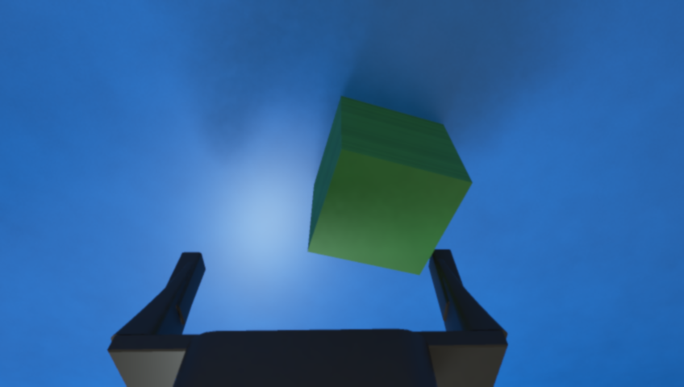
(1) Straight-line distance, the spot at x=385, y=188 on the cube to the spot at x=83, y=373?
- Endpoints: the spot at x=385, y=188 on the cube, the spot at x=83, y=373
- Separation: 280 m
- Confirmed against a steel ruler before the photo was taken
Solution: Roughly 277 millimetres. The 280 m figure must have the wrong number or unit.
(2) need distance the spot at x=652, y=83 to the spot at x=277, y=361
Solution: 181 millimetres.
